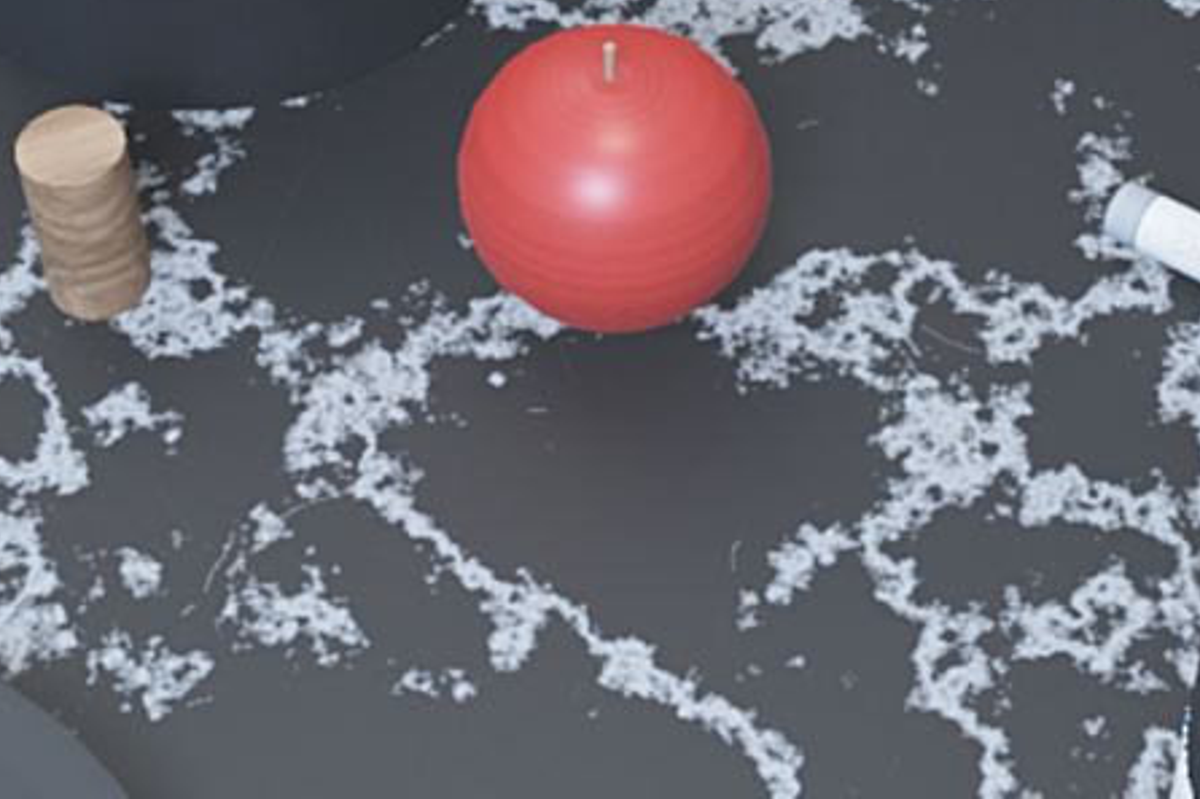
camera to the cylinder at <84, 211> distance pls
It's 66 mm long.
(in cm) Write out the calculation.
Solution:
Physical span ~ 6.6 cm (as stated)
Endpoints: (60, 108), (112, 315)
Span in the image = sqrt((112 - 60)**2 + (315 - 108)**2) = 213 px
Focal length ~ 3150 px
Distance = focal length * physical span / span in the image = 3150 * 6.6 / 213 = 97.6 cm
